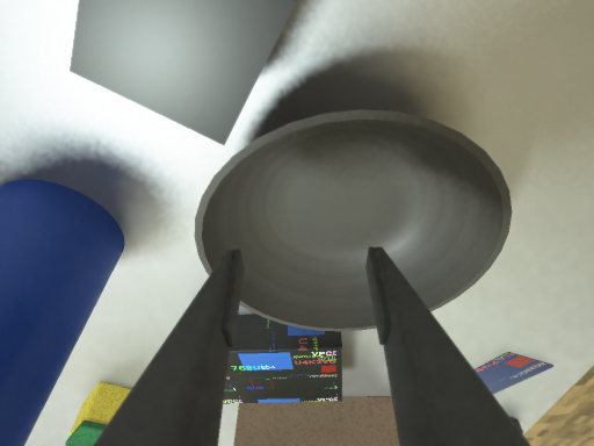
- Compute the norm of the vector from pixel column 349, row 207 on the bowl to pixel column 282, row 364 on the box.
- 12.8 centimeters
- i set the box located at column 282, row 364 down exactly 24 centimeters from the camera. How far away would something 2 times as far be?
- 48 centimeters
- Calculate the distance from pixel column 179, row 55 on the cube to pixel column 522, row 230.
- 18.9 centimeters
